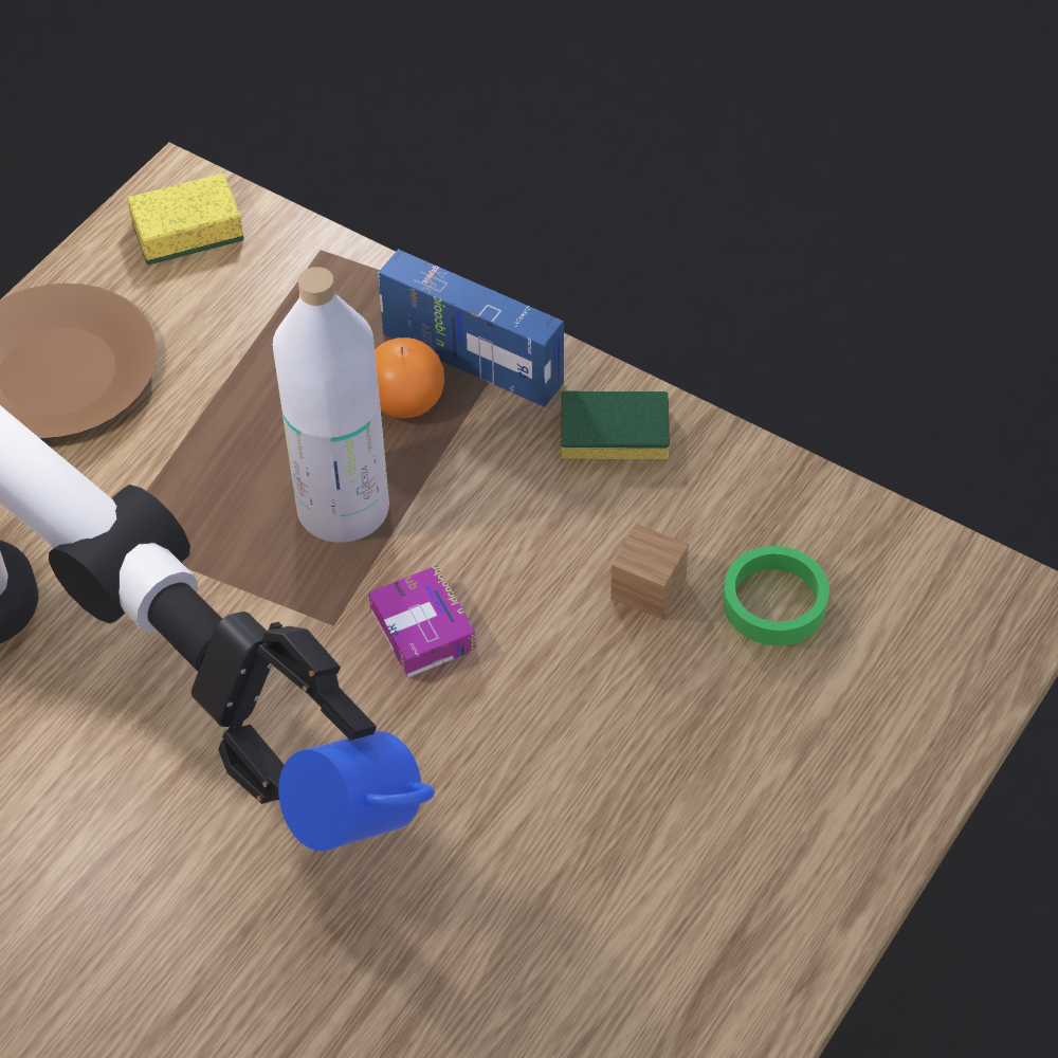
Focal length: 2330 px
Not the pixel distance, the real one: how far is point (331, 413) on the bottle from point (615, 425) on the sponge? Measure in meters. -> 0.32 meters
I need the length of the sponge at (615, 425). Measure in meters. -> 0.1 meters
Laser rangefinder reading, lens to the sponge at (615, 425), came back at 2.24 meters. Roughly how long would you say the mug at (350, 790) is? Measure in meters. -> 0.11 meters
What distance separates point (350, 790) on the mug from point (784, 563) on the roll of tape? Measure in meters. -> 0.56 meters
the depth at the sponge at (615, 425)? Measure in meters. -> 2.24 meters
